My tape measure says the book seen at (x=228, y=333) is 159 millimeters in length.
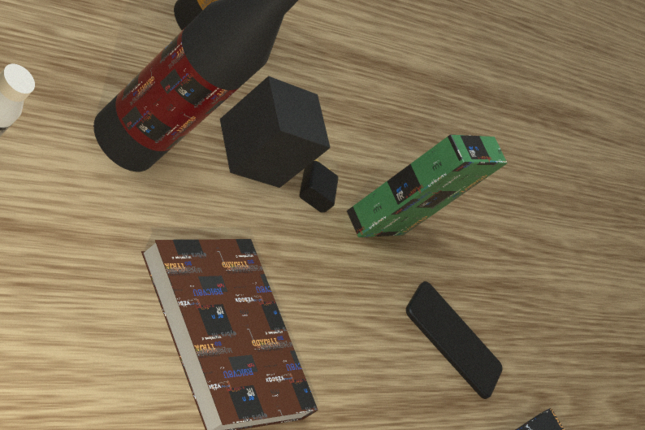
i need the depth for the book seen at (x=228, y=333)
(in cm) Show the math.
Actual span ≈ 15.9 cm, as given
Opposite edges: (196, 239), (263, 425)
Span in the image = sqrt((263 - 196)^2 + (425 - 239)^2) = 198 px
Focal length ≈ 1280 px
Distance from the camera = focal length * actual span / span in the image = 1280 * 15.9 / 198 = 102.8 cm
